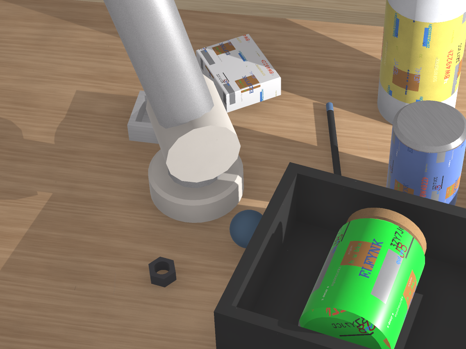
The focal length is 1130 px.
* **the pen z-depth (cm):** 125.8
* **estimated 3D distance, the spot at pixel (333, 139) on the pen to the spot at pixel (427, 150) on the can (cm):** 17.4
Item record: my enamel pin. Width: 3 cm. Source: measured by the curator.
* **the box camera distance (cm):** 131.1
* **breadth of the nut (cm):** 2.6
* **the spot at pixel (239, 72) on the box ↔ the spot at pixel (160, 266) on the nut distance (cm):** 28.1
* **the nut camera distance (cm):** 114.6
